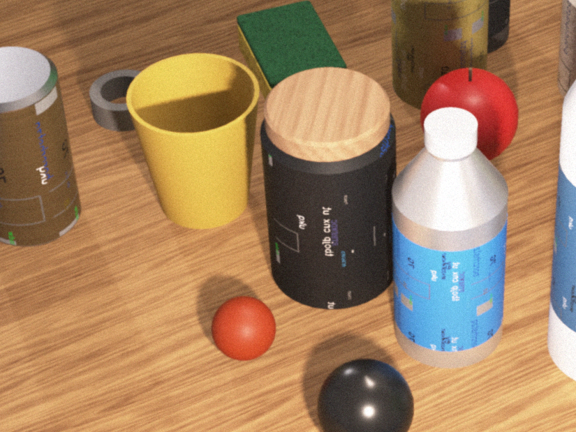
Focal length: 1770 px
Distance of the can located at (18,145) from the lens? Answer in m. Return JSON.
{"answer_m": 1.122}
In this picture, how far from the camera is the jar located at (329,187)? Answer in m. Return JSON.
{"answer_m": 1.049}
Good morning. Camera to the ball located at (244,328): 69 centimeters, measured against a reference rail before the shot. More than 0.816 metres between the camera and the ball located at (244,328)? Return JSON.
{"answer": false}
